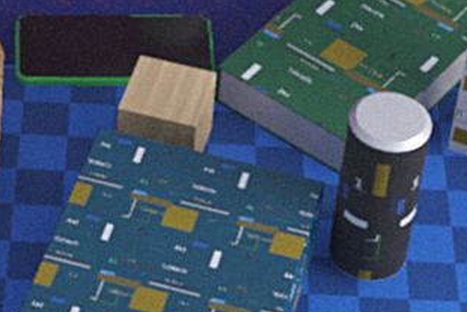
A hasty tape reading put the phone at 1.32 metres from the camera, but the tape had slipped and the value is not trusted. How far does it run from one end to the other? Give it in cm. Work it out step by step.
Distance from the camera ≈ 155.8 cm
Edges: (17, 50), (211, 50)
Apparent size = 211 - 17 = 194 px
Focal length ≈ 2090 px
Physical size = distance from the camera · apparent size / focal length = 155.8 · 194 / 2090 = 14.5 cm
